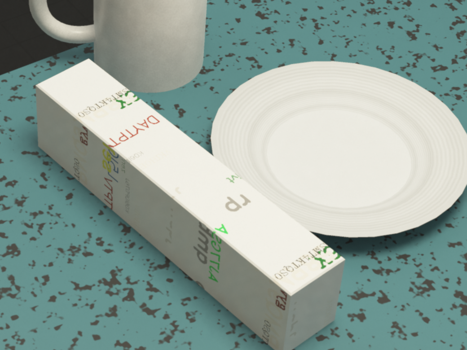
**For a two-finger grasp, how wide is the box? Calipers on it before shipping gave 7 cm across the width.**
7 cm wide.

